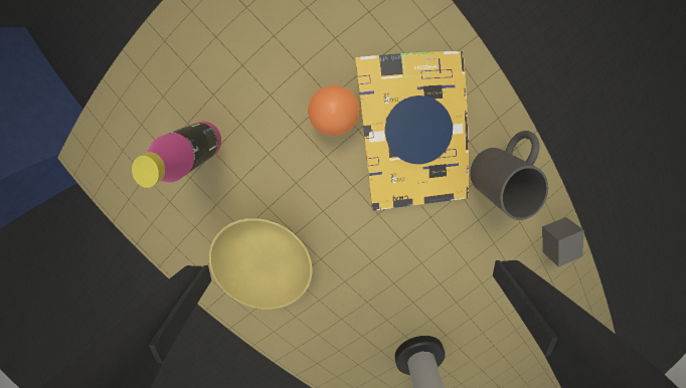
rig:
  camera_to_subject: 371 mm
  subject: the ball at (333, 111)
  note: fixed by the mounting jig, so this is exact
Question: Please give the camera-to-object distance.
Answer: 371 mm

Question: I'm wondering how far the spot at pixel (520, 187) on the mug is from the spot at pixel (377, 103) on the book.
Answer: 235 mm

